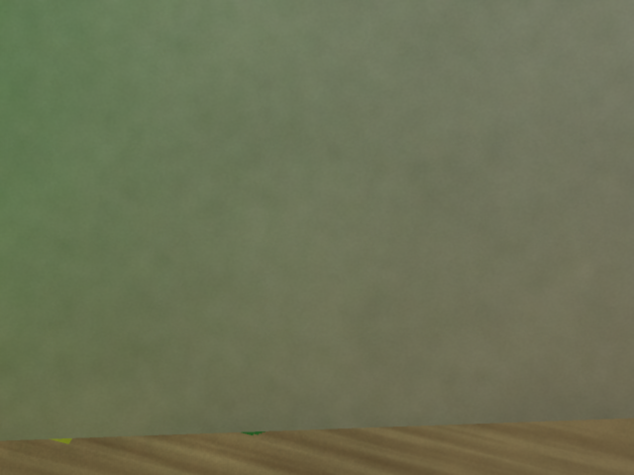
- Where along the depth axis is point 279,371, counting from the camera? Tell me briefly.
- Point 279,371 sits about 41.6 centimeters away.
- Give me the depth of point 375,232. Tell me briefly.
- It's 38.3 centimeters away.
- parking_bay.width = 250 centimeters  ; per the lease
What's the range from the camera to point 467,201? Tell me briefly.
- Around 37.7 centimeters.
